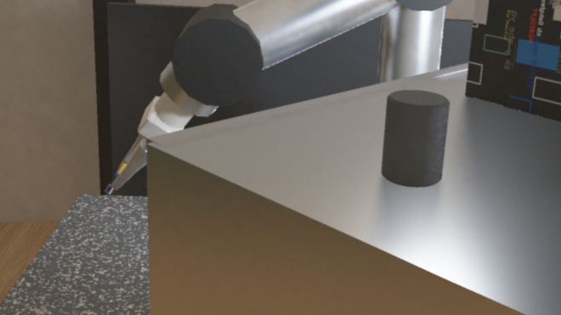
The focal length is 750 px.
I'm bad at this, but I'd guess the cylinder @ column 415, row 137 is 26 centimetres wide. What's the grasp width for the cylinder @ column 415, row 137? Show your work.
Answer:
Depth: about 30.5 cm
Edges: (384, 135), (445, 141)
Size in the image = sqrt((445 - 384)^2 + (141 - 135)^2) = 61 px
True size = depth * size in the image / focal length = 30.5 * 61 / 750 = 2.5 cm
